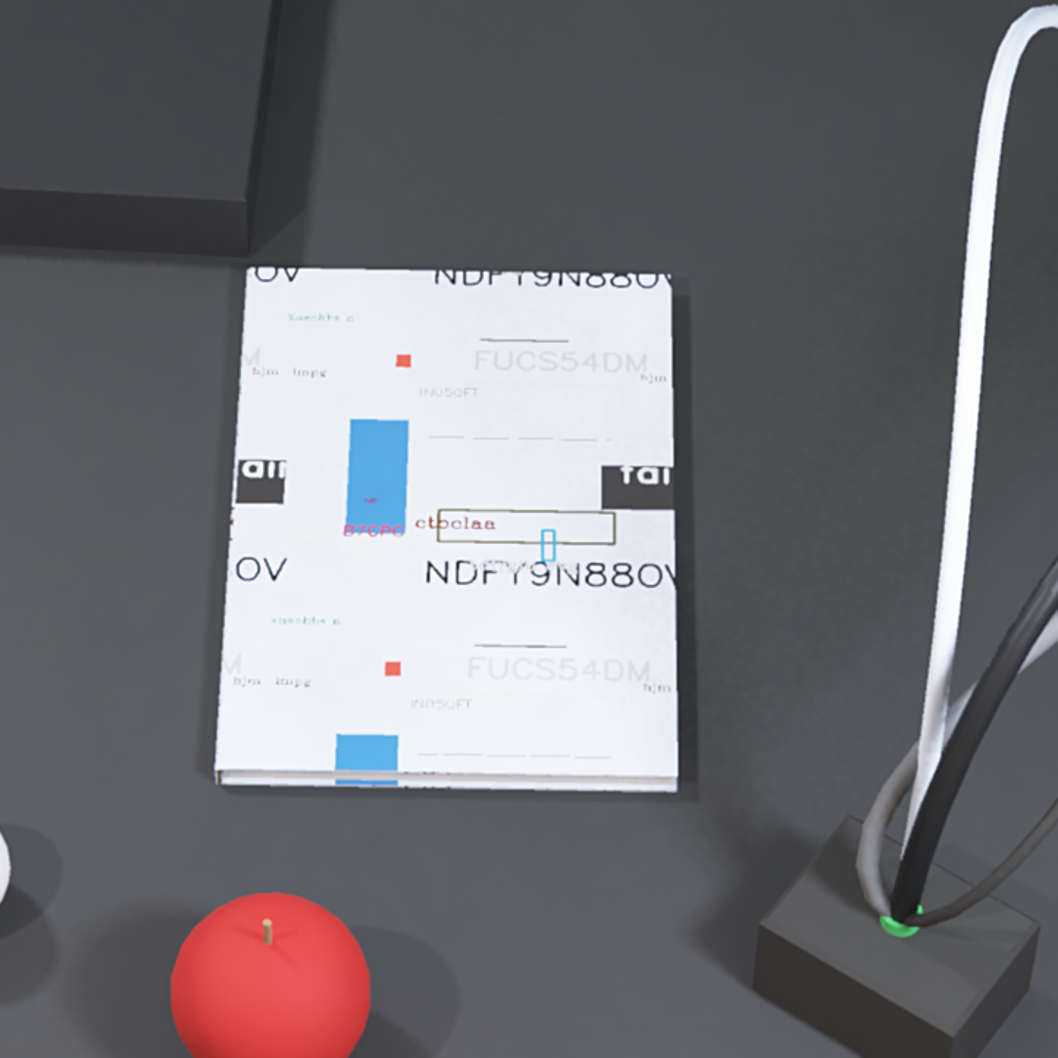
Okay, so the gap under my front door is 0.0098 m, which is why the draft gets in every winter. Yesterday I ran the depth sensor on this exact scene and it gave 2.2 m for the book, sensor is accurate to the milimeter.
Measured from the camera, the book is 2.2 m away.
